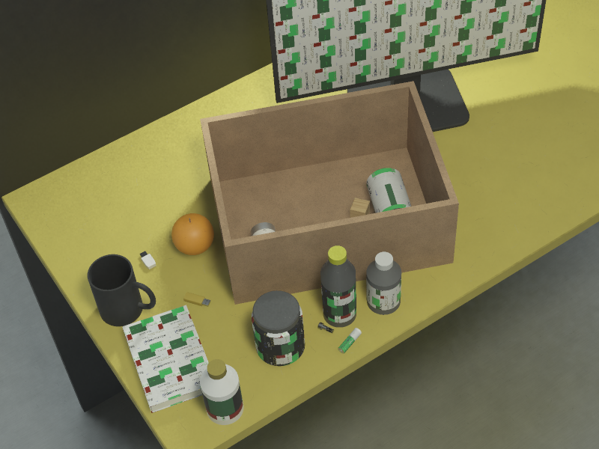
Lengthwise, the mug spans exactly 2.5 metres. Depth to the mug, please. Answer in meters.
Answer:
approx. 1.92 metres
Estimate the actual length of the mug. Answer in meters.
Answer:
Roughly 0.13 metres. The 2.5 metres figure must have the wrong number or unit.
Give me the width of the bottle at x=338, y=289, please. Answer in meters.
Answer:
approx. 0.06 metres
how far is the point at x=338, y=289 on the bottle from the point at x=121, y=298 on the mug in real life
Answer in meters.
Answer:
approx. 0.37 metres
